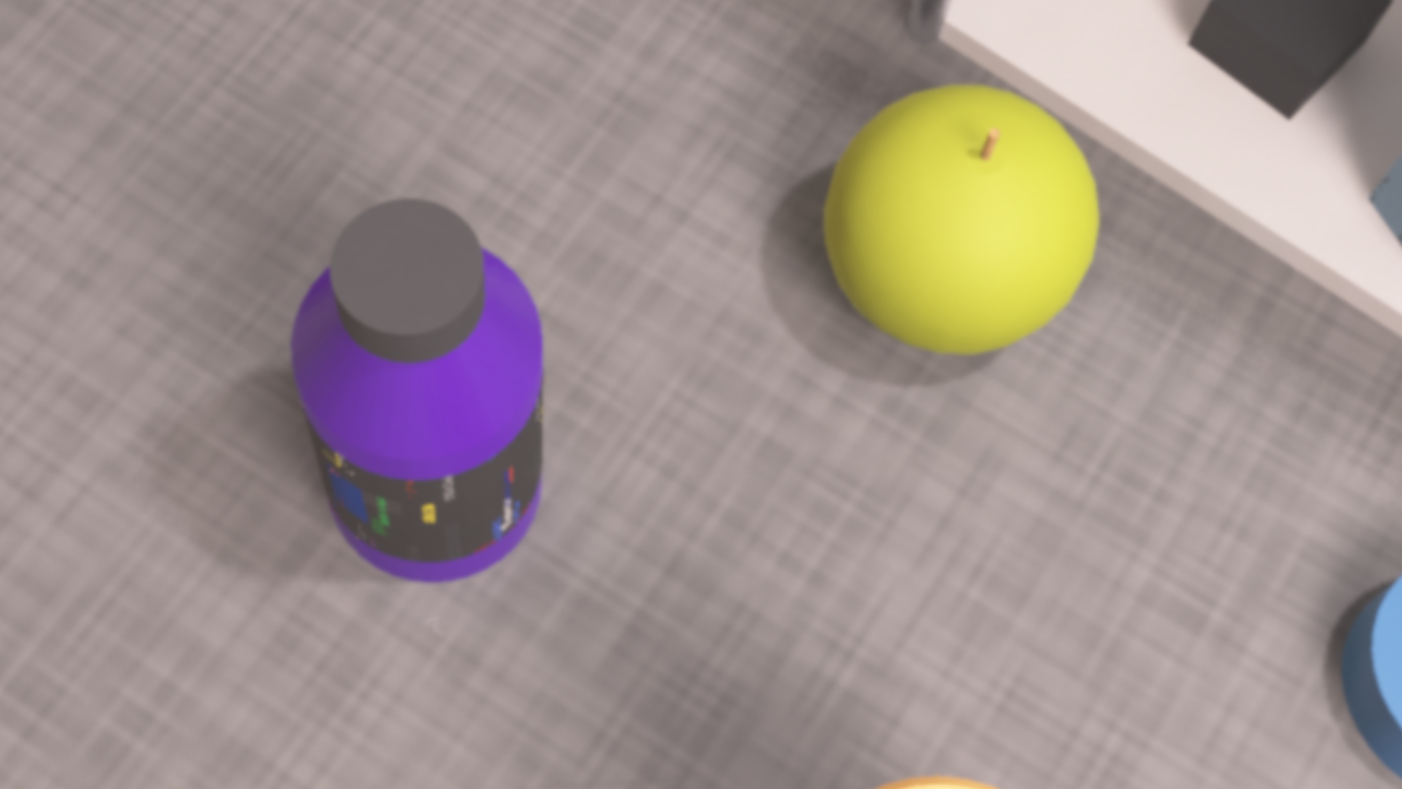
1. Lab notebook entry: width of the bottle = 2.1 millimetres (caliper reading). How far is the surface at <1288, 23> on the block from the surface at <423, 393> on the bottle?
264 millimetres
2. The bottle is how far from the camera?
395 millimetres
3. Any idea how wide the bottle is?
That 2.1 millimetres doesn't fit this picture. I'd estimate 50 millimetres.
